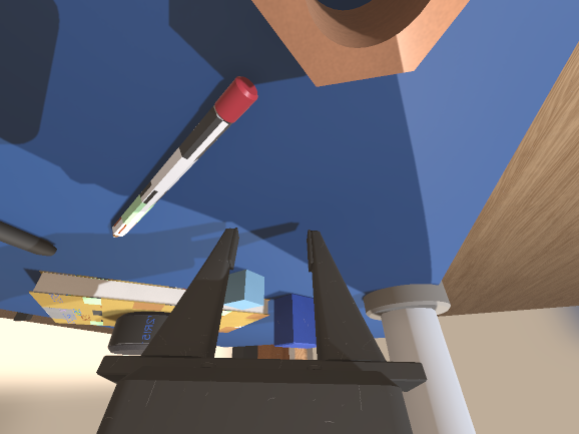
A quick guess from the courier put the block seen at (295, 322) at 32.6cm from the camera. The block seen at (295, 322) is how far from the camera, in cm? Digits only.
26.7

